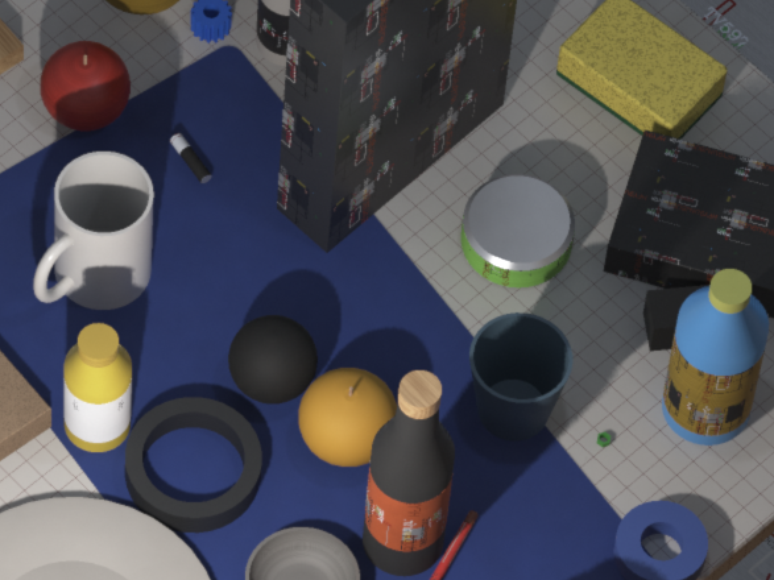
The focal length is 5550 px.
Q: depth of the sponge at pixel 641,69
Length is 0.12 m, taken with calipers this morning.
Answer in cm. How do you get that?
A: True size ≈ 12.0 cm (your figure)
Opposite edges: (579, 26), (703, 115)
Size in pixels = √((703 − 579)² + (115 − 26)²) = 153 px
Depth = focal length × true size / size in pixels = 5550 × 12.0 / 153 = 435.3 cm
